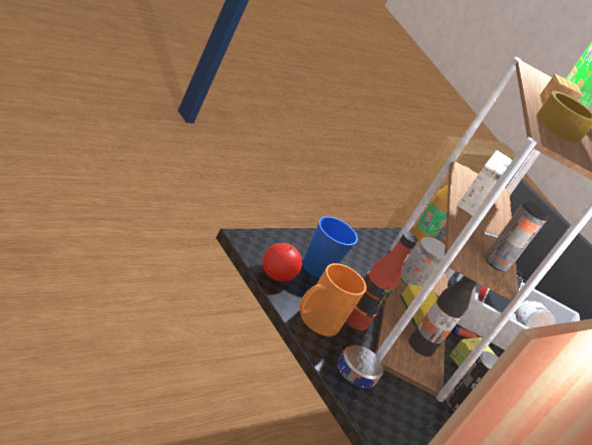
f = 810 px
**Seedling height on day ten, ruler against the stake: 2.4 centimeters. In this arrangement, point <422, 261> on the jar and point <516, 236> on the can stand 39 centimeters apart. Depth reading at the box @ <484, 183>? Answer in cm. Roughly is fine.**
That's 170 centimeters.

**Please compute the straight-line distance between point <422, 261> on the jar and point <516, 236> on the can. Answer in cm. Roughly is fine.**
It comes to 39 centimeters.

